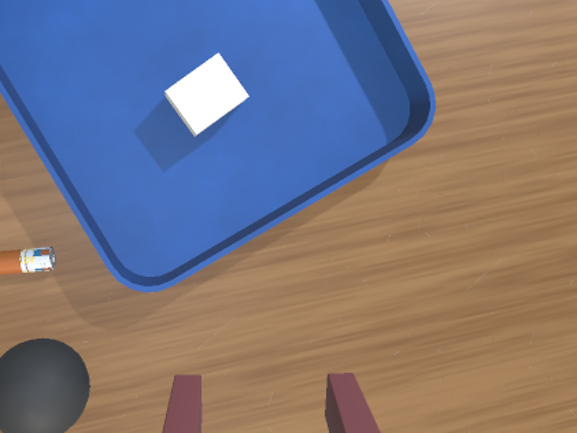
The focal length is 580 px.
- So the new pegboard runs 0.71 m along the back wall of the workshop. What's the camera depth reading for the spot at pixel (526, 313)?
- 0.422 m
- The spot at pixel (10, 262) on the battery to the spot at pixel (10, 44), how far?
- 0.131 m
